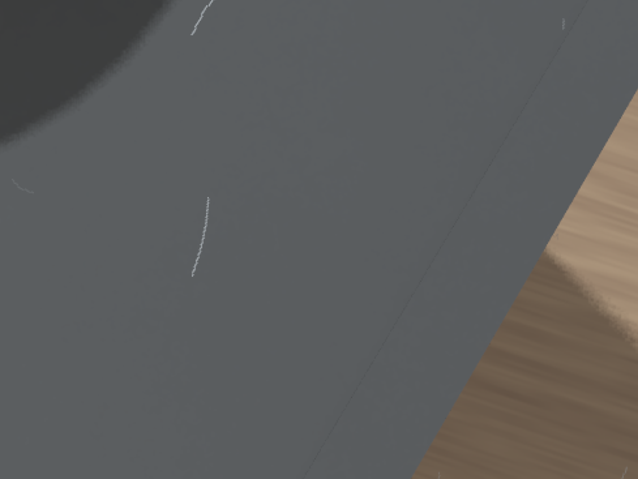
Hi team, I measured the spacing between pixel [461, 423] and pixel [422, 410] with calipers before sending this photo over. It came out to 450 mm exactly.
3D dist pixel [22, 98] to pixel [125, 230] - 16 mm.
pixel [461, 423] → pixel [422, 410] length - 450 mm.
